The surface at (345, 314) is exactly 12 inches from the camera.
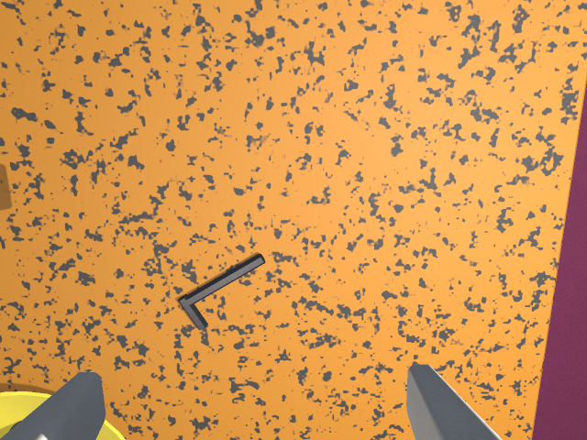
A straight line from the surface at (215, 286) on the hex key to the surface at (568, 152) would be 8 inches long.
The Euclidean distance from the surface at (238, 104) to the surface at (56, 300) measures 6 inches.
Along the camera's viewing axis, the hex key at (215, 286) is 12 inches out.
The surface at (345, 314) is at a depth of 12 inches.
